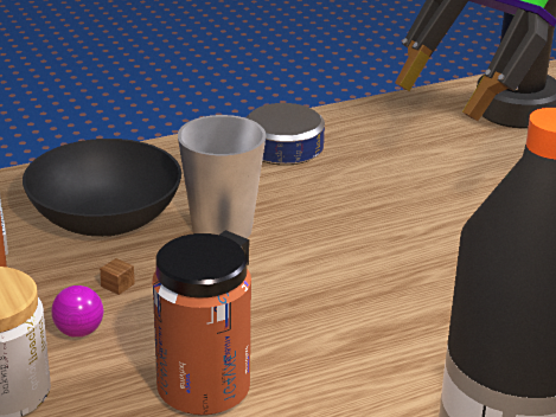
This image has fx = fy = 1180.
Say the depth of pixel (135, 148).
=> Along the camera's viewing axis, pixel (135, 148) is 46.3 in out.
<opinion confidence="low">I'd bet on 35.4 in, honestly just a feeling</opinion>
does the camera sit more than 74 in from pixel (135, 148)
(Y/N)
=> N
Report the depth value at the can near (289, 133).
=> The distance between the lens and the can near (289, 133) is 48.2 in.
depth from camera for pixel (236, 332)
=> The range from the camera to pixel (236, 332) is 34 in.
